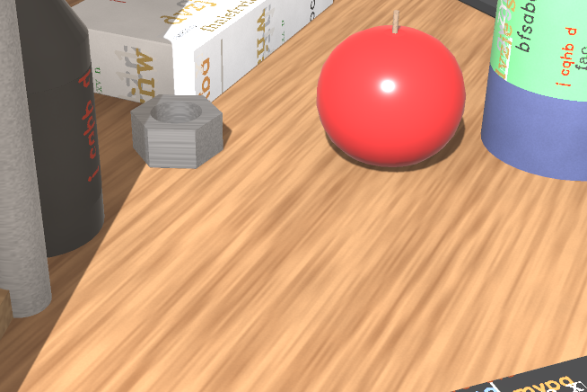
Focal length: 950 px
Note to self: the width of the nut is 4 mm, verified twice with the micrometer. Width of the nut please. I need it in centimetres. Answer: I think there's been a mix-up: it looks like 4 centimeters, not 4 mm.
